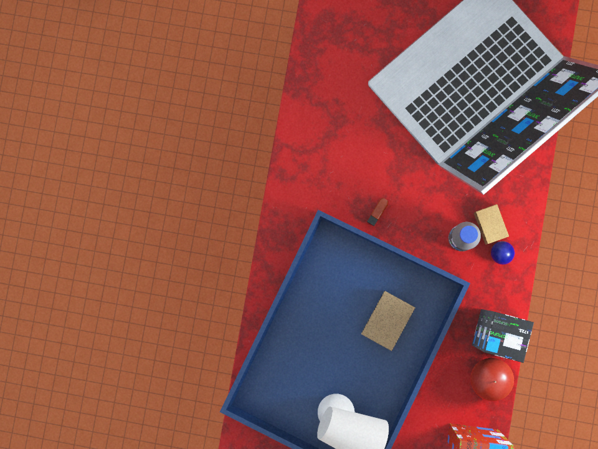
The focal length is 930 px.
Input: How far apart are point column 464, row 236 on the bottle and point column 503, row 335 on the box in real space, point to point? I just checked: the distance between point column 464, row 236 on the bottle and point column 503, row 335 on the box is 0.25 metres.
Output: 0.25 metres.
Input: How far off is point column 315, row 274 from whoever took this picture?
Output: 2.36 metres.
